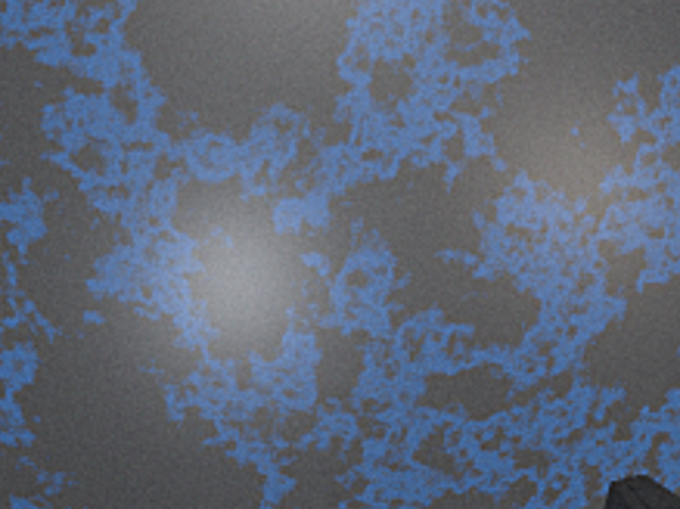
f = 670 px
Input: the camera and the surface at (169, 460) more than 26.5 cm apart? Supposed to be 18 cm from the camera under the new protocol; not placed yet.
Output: No.
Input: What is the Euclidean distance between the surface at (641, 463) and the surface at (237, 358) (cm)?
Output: Looks like 16 cm.
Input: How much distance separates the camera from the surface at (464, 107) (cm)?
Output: The camera is 19.5 cm from the surface at (464, 107).
